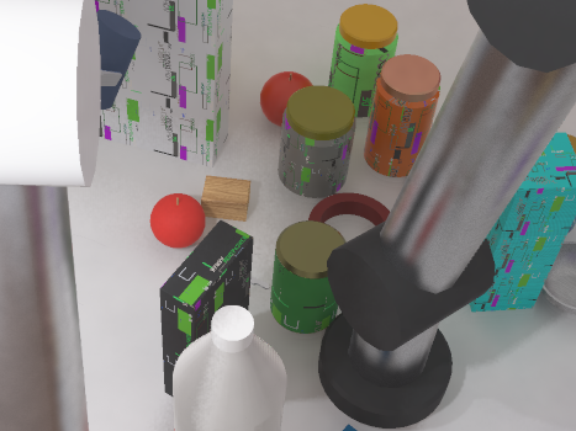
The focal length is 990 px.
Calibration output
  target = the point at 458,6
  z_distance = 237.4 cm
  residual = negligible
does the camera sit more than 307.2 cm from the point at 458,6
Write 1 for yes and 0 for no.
0
